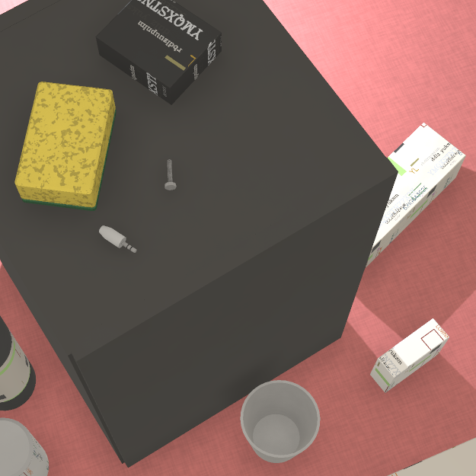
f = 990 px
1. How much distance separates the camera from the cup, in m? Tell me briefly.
I'd say 1.213 meters.
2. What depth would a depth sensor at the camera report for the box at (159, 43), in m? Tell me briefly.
Somewhere near 0.852 meters.
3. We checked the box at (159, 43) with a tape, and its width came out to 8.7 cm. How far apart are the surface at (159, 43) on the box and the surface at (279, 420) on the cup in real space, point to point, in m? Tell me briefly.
I get 0.526 meters.
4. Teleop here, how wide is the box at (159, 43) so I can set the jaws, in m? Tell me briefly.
0.087 meters
